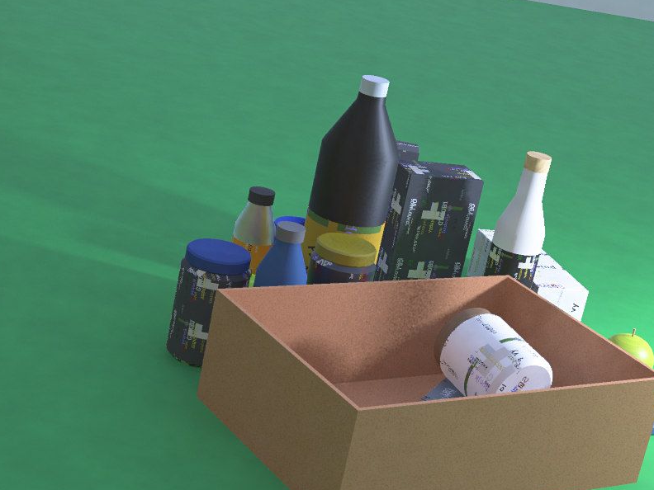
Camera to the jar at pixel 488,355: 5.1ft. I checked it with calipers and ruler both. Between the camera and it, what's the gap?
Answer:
5.1ft.
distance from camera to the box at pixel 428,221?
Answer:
6.2ft.
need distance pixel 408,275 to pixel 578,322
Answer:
1ft.
